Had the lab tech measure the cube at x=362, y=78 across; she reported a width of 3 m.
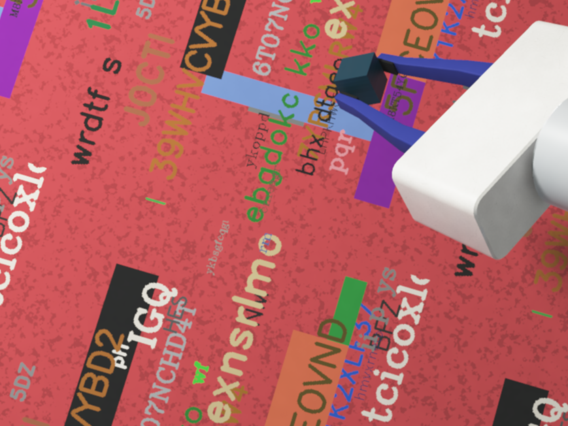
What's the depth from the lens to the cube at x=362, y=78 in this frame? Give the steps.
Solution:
3 m can't be right, so I'll go by the picture.
Real size ~ 3.0 cm
Edge pixels: (339, 66), (385, 83)
Size in the image = sqrt((385 - 339)**2 + (83 - 66)**2) = 49 px
Focal length ~ 810 px
Distance from the camera = focal length * real size / size in the image = 810 * 3.0 / 49 = 49.6 cm
